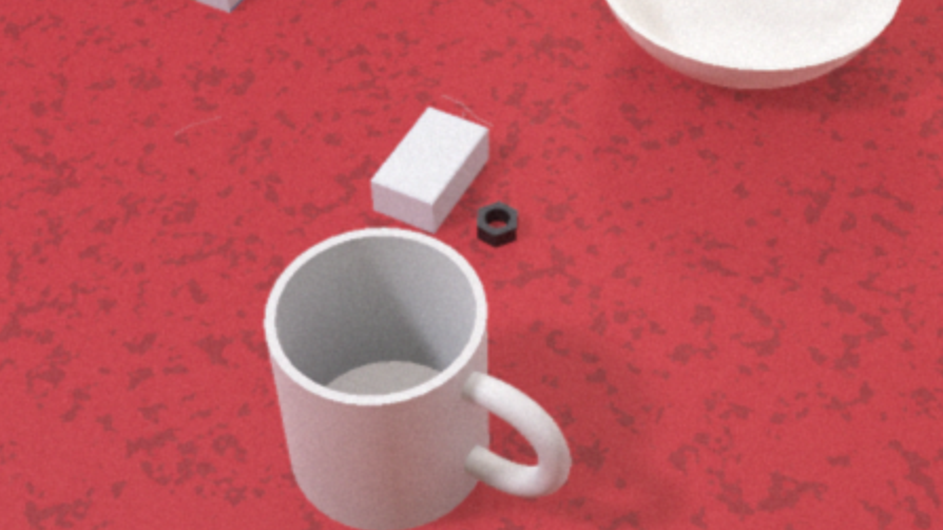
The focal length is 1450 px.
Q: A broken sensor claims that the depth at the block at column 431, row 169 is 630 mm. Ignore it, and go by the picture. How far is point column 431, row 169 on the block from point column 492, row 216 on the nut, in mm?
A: Roughly 31 mm in a straight line.
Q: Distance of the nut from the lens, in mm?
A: Somewhere near 590 mm.
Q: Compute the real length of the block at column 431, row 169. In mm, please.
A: That's around 51 mm.
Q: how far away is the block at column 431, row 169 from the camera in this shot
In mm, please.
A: Estimated at 588 mm.
